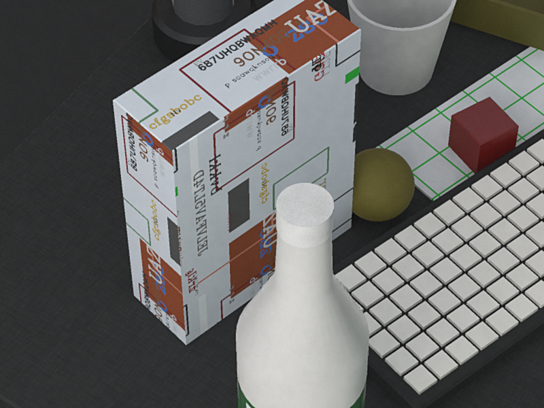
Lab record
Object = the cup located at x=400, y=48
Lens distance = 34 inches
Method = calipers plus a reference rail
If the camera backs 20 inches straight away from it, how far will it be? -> 54 inches
